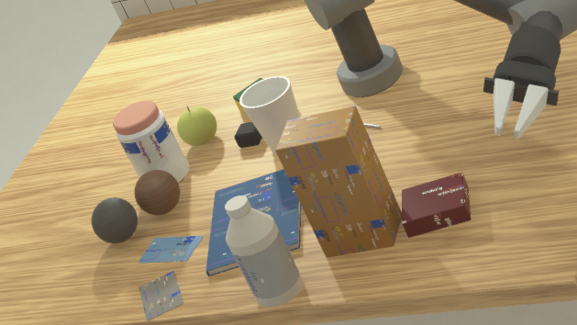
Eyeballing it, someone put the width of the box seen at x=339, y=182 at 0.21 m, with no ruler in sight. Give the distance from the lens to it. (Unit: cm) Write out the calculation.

True span ≈ 11.3 cm
Opposite edges: (299, 201), (381, 166)
Span in the image = sqrt((381 - 299)^2 + (201 - 166)^2) = 89 px
Focal length ≈ 1460 px
Depth = focal length * true span / span in the image = 1460 * 11.3 / 89 = 185.4 cm
